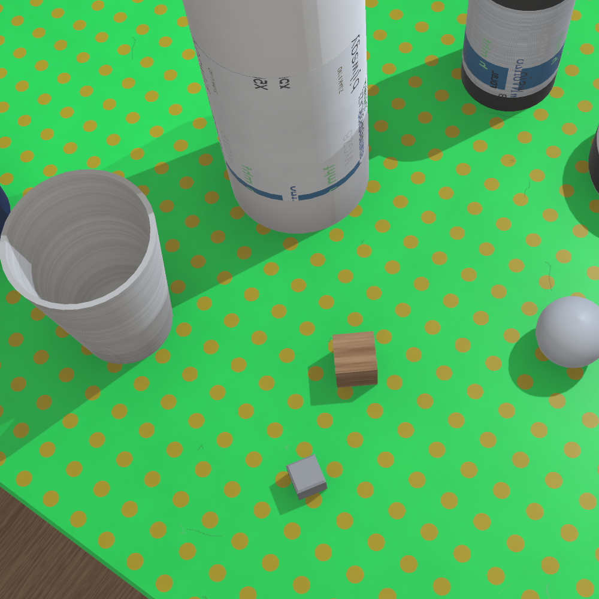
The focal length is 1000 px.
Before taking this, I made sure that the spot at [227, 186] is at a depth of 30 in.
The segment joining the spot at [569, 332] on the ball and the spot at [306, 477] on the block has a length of 7.6 in.
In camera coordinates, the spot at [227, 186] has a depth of 30 in.
